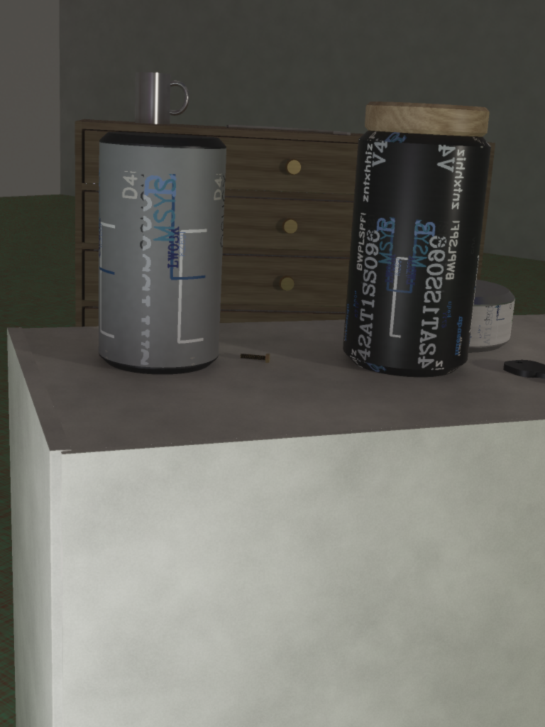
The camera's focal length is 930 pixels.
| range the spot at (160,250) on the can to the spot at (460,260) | 159 mm |
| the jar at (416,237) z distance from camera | 485 mm |
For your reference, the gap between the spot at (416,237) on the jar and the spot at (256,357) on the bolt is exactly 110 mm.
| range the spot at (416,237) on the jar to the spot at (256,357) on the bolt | 110 mm |
